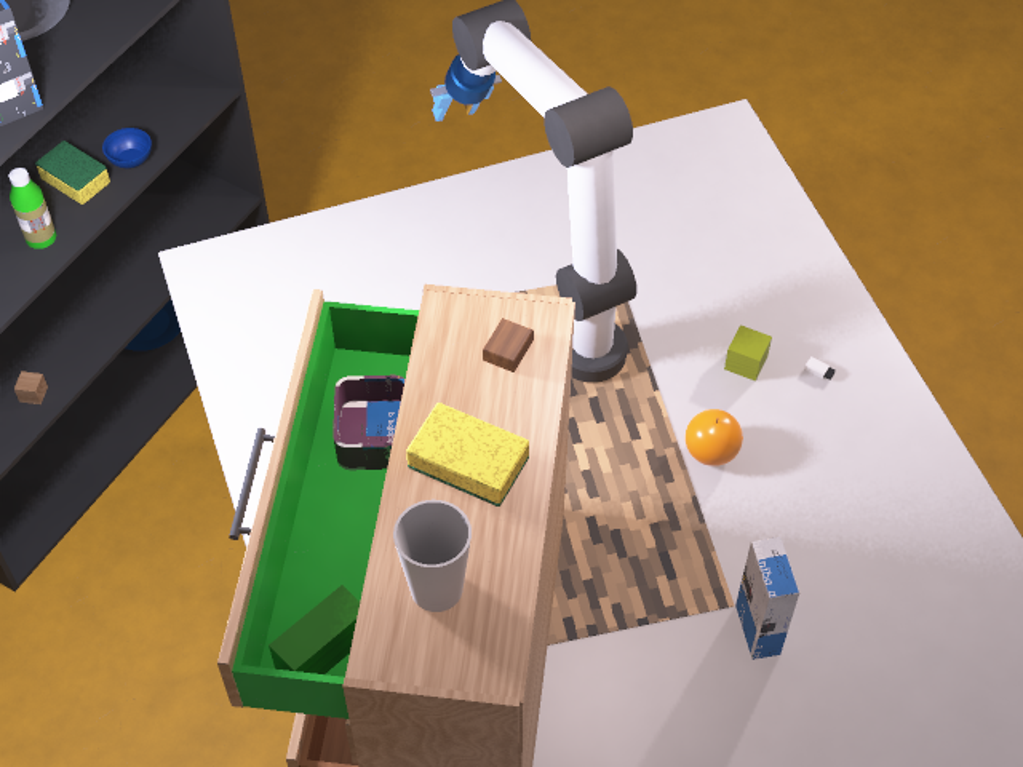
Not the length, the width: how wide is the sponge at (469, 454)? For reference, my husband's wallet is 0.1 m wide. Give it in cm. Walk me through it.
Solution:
Distance from the camera ≈ 170.4 cm
Edges: (453, 486), (481, 421)
Size in pixels = √((481 - 453)² + (486 - 421)²) = 71 px
Focal length ≈ 1590 px
Real size = distance from the camera × size in pixels / focal length = 170.4 × 71 / 1590 = 7.6 cm
